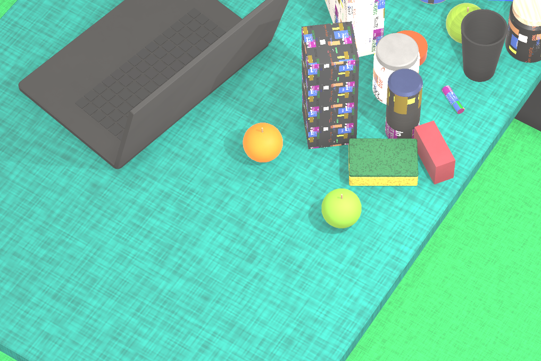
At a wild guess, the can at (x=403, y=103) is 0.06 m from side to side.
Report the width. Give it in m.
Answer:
Roughly 0.05 m
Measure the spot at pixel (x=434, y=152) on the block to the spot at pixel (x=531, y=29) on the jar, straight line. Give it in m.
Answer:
Roughly 0.26 m
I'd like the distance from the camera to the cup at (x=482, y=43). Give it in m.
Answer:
Roughly 2.94 m
